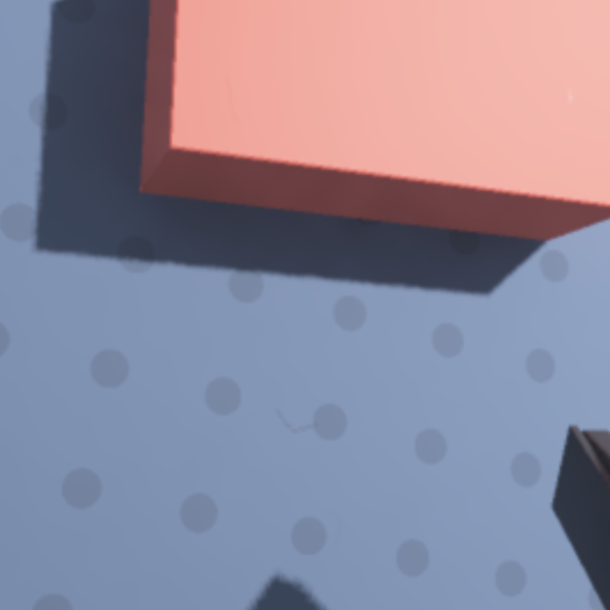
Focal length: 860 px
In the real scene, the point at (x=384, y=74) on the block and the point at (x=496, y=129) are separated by 2.1 centimetres, point to point.
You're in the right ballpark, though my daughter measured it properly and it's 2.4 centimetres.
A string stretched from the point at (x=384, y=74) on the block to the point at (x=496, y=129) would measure 2.4 centimetres.
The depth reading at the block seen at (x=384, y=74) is 16 centimetres.
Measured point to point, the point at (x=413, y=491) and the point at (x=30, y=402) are 7.9 centimetres apart.
